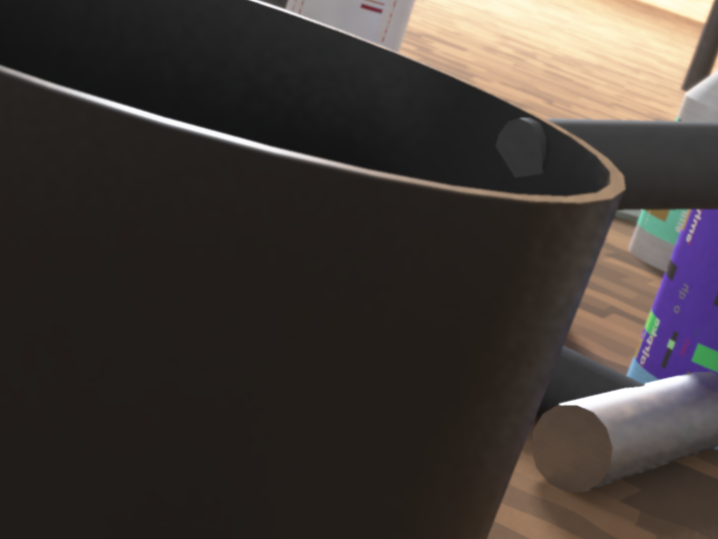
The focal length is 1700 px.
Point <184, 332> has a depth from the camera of 10.4 inches.
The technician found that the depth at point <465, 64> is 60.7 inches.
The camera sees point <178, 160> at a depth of 10 inches.
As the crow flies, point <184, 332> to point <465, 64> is 51.2 inches.
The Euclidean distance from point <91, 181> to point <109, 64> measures 7.7 inches.
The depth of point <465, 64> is 60.7 inches.
